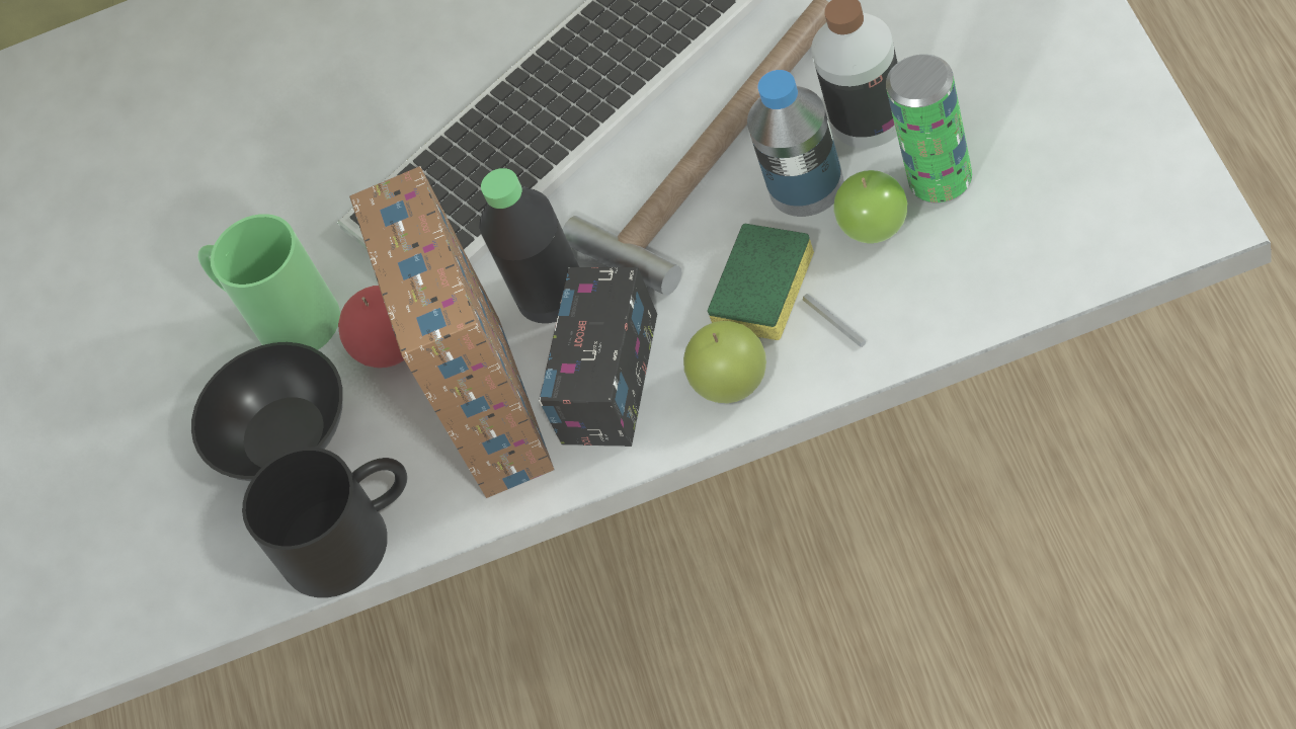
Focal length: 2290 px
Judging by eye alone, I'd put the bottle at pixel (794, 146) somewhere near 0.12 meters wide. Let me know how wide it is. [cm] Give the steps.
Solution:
Depth ≈ 185.2 cm
Endpoints: (756, 153), (830, 131)
Size in the image = √((830 − 756)² + (153 − 131)²) = 77 px
True size = depth × size in the image ÷ focal length = 185.2 × 77 ÷ 2290 = 6.2 cm
